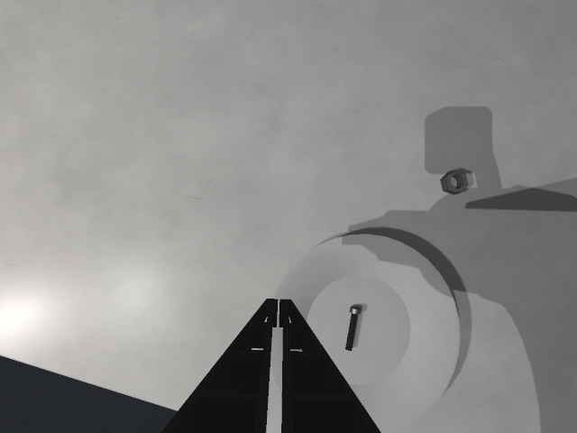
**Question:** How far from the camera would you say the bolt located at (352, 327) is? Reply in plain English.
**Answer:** 10.7 in or so.

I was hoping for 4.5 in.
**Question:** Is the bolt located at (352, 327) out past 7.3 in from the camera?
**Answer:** Yep.

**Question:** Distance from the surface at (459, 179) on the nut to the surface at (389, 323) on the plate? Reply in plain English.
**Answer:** Straight line: 5.8 in.

